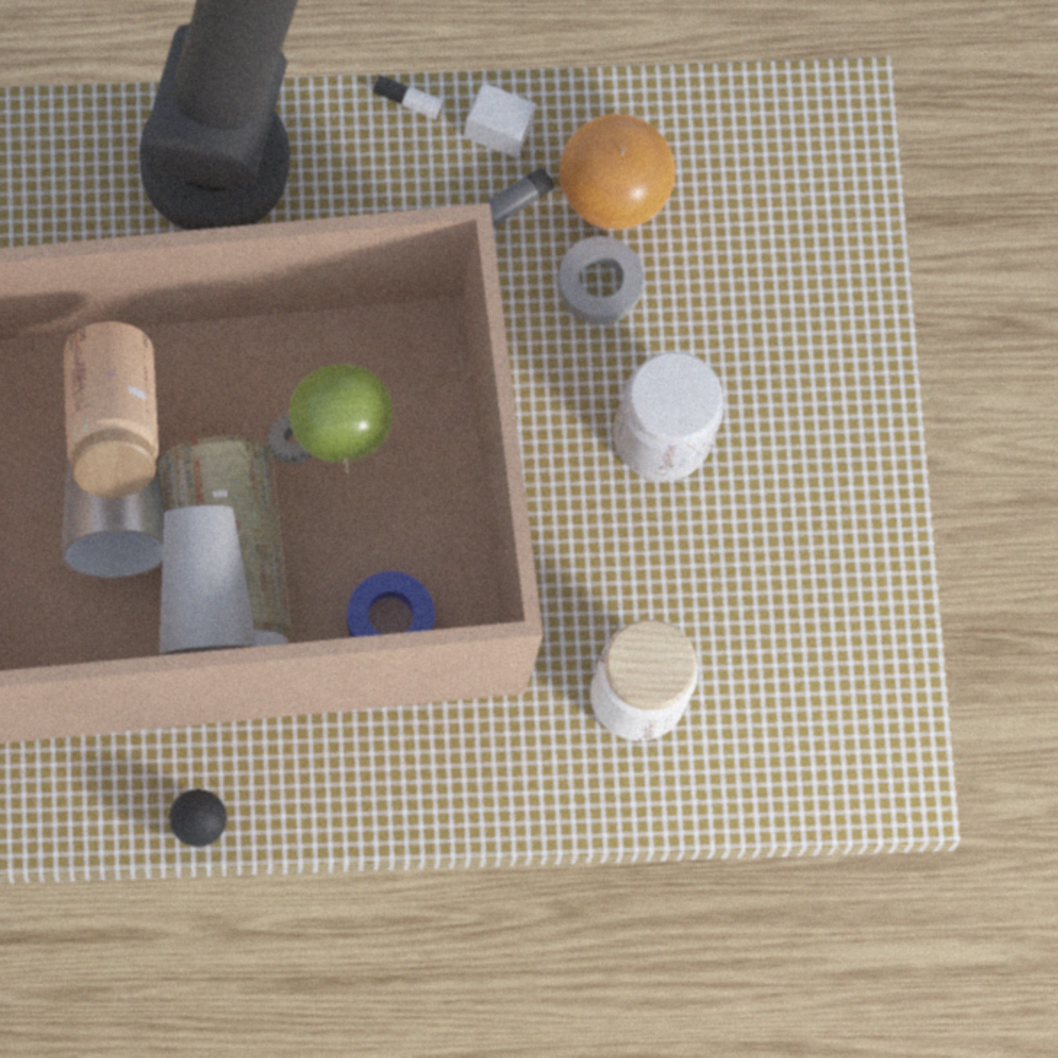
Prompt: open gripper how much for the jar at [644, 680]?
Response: 0.06 meters

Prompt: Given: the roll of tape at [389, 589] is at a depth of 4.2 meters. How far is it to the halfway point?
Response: 2.1 meters

